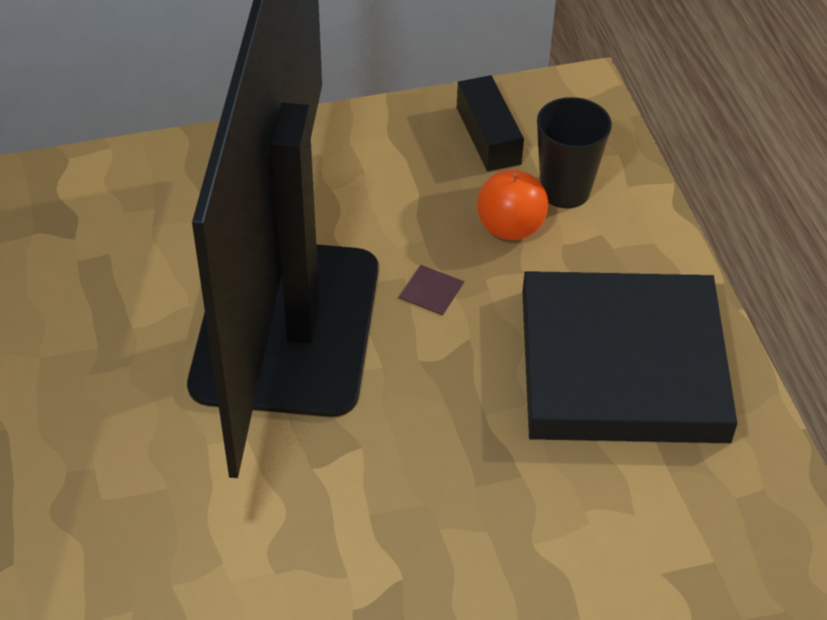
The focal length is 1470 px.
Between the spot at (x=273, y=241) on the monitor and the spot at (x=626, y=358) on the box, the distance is 0.37 metres.
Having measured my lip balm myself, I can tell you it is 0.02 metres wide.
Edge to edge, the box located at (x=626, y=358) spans 0.2 metres.
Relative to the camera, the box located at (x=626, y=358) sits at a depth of 1.44 metres.
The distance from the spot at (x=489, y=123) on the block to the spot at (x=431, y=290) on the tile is 0.23 metres.
